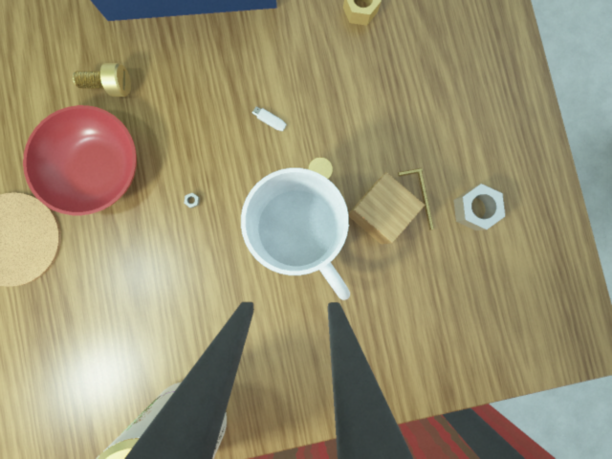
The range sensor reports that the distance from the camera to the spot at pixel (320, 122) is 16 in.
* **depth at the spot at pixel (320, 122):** 16 in
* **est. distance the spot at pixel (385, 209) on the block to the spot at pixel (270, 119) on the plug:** 7 in
